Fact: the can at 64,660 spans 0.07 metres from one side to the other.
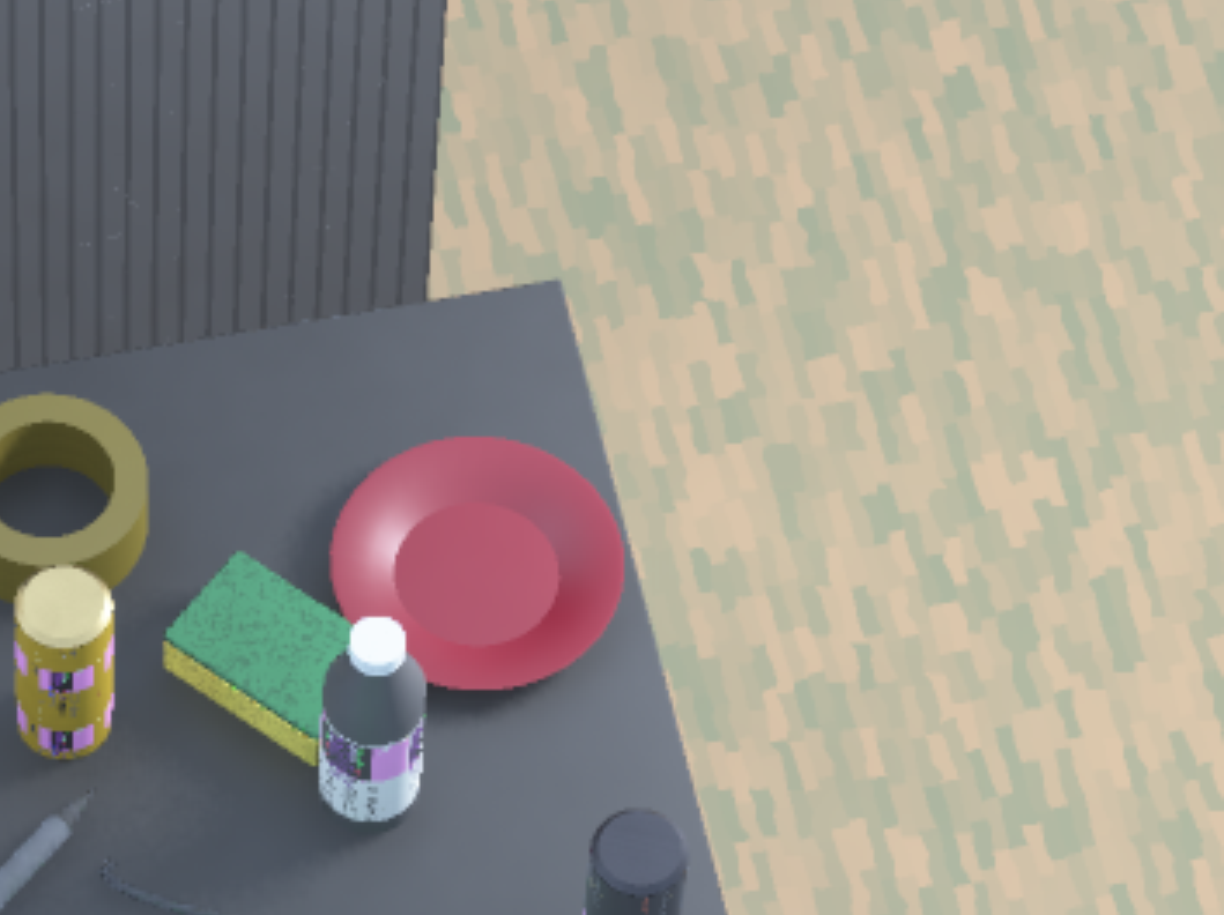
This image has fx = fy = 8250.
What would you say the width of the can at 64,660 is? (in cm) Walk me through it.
True span ≈ 7.0 cm (from the question)
Answer: 7.0 cm
